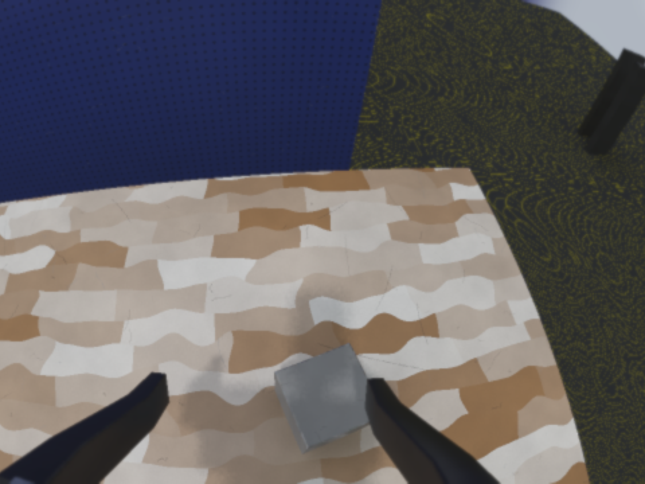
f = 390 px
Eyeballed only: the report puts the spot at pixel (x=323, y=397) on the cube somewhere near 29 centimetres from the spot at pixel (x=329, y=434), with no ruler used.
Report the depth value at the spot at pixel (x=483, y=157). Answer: About 183.1 centimetres from the camera.
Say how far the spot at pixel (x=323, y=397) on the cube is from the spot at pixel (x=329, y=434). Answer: That's roughly 1.8 centimetres.
